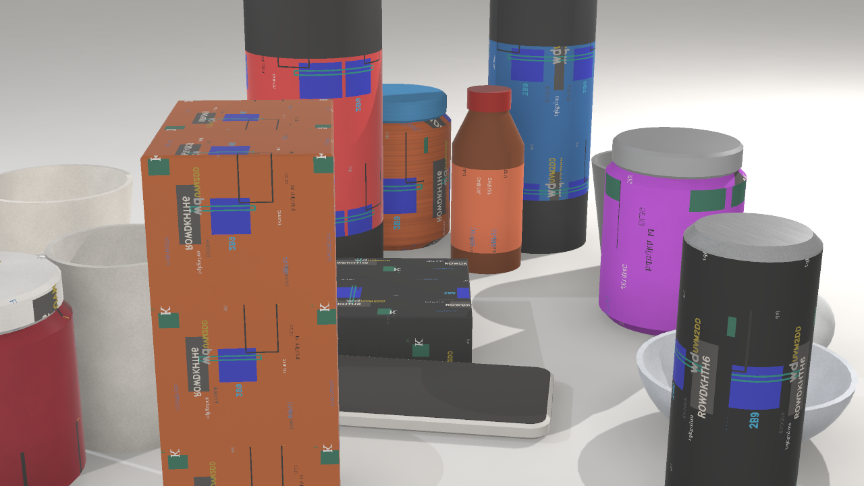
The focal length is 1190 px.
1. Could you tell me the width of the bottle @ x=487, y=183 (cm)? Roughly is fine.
5
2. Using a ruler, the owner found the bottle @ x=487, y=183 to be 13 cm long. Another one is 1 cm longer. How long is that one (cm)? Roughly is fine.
14
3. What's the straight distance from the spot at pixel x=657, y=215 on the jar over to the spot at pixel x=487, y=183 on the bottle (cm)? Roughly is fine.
15
